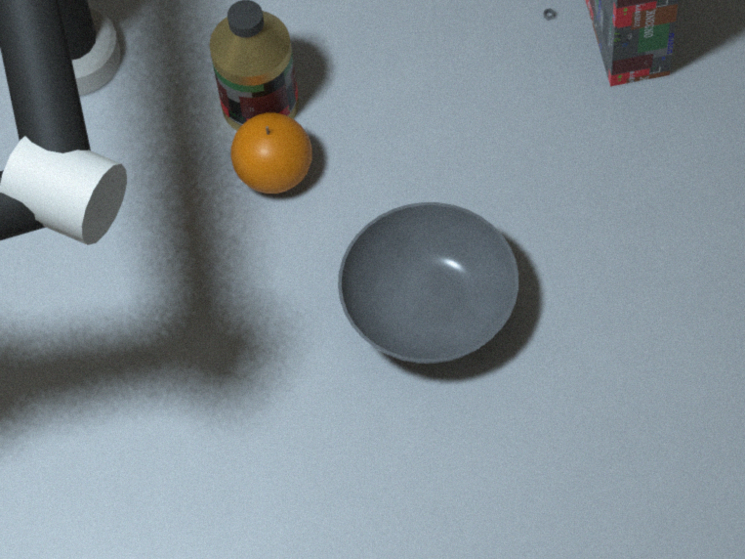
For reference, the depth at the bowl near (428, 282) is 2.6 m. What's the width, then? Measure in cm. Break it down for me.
Distance = 260.0 cm, as given
Opposite edges: (338, 282), (517, 282)
Size in the image = 517 - 338 = 179 px
Focal length ≈ 2270 px
Actual size = distance · size in the image / focal length = 260.0 · 179 / 2270 = 20.5 cm
